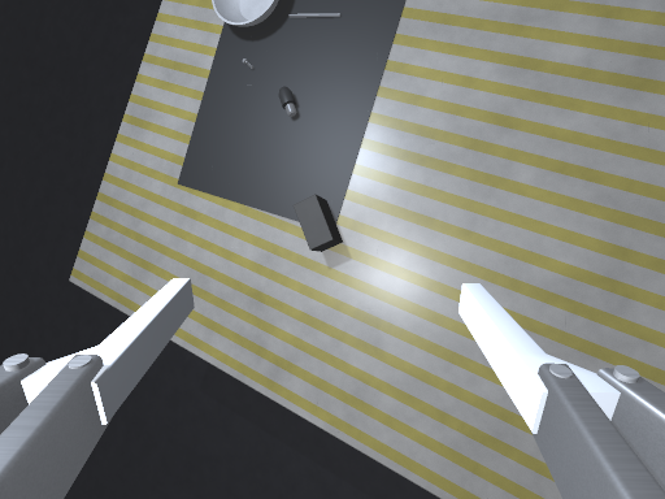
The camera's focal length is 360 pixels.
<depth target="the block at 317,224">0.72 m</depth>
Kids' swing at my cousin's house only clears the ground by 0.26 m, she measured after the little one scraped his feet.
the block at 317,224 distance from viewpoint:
0.72 m
